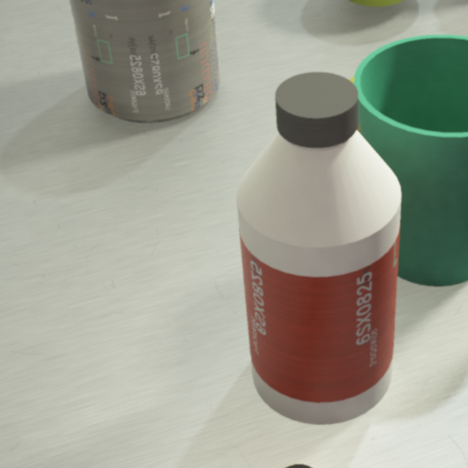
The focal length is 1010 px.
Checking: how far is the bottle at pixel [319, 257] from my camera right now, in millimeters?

372mm

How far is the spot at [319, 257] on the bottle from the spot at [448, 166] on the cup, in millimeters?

94mm

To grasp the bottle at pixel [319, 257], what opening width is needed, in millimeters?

62mm

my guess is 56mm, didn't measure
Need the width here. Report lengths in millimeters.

62mm

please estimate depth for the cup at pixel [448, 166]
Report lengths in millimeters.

438mm

